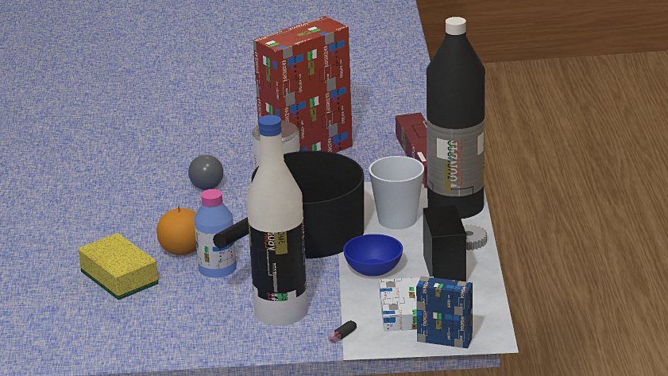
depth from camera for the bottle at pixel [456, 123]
8.4 feet
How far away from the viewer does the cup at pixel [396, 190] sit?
8.4 feet
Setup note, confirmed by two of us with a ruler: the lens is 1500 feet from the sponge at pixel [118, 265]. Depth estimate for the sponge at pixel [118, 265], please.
1500 feet can't be right. It looks like about 8.1 feet.
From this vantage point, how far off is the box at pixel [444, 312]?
7.6 feet
